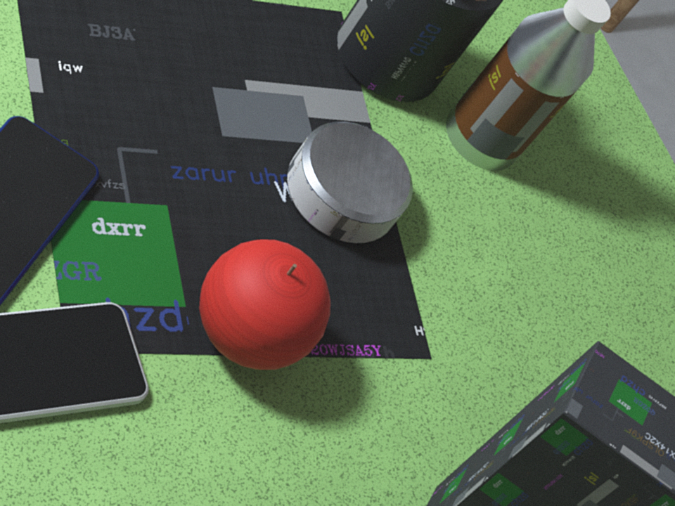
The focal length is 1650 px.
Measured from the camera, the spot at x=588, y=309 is 1220 mm away.
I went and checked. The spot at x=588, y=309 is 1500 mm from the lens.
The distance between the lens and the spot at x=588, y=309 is 1500 mm.
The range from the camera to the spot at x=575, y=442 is 1105 mm.
